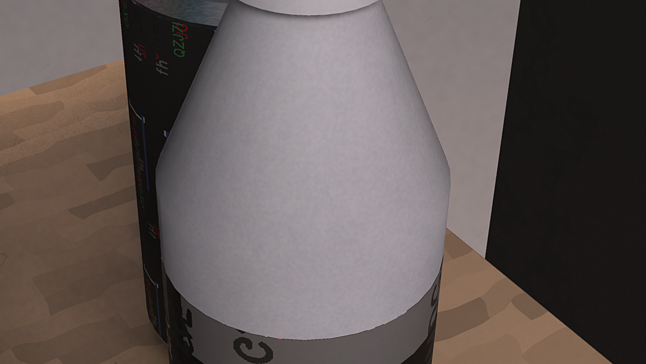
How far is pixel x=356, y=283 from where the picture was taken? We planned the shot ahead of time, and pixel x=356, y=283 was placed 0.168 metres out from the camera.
0.168 metres

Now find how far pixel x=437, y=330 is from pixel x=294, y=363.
0.132 metres

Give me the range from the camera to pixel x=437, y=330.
0.302 metres

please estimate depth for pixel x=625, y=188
0.519 metres

